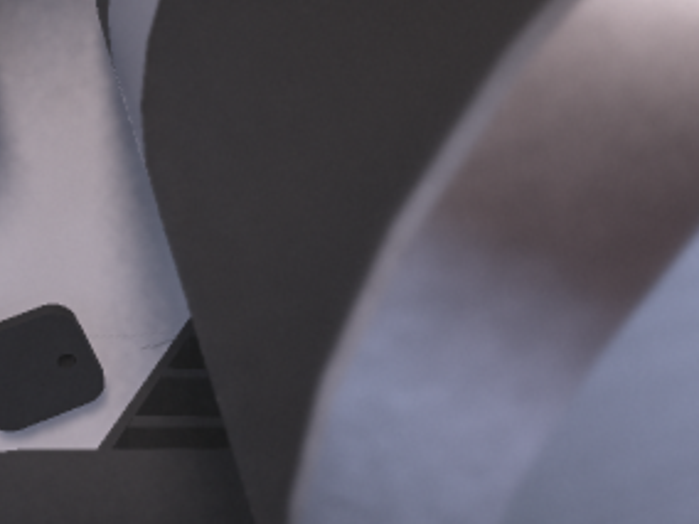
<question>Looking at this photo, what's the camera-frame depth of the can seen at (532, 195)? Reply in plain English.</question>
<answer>That's 0.019m.</answer>
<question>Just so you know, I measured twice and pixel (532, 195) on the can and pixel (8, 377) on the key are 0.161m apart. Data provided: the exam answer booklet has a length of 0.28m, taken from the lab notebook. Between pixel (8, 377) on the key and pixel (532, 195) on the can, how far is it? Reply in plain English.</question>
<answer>It comes to 0.161m.</answer>
